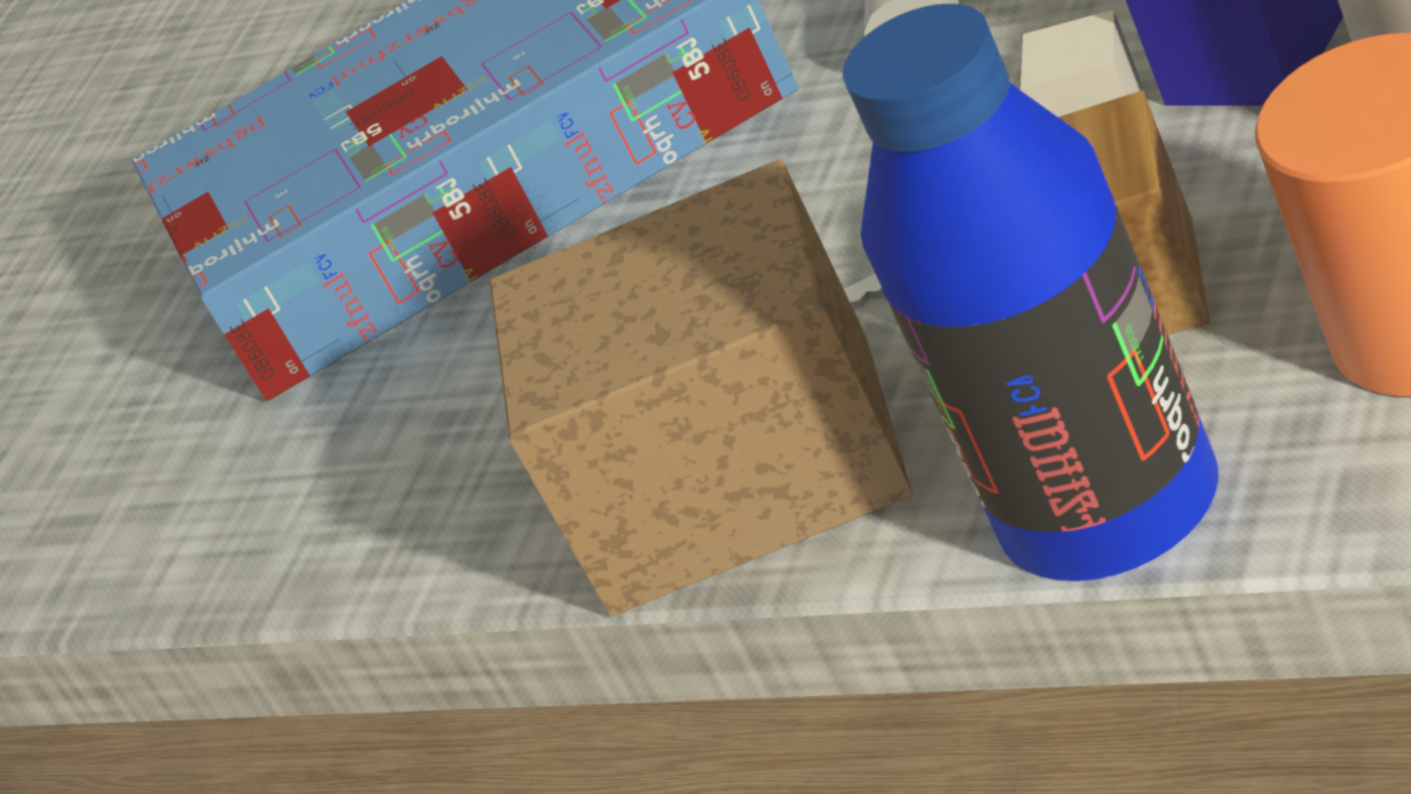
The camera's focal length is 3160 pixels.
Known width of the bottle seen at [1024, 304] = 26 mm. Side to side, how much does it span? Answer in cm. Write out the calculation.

Physical size ≈ 2.6 cm (your figure)
So the width is 2.6 cm.
